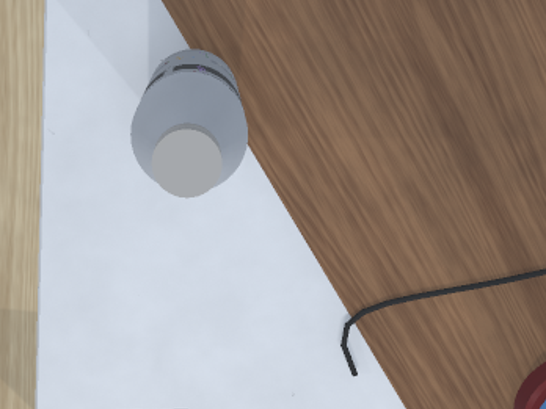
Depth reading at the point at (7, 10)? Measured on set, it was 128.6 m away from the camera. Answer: It looks closer to 128.6 centimeters, so I'd double-check that 128.6 m.
